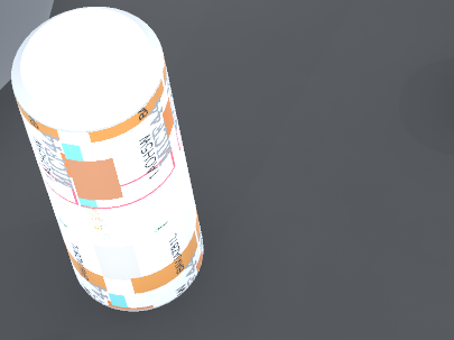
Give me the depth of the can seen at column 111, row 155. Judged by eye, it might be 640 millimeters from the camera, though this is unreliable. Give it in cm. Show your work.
Real size ≈ 5.1 cm
Edge pixels: (43, 176), (181, 142)
Size in pixels = √((181 − 43)² + (176 − 142)²) = 142 px
Focal length ≈ 1660 px
Distance = focal length × real size ÷ size in pixels = 1660 × 5.1 ÷ 142 = 59.6 cm
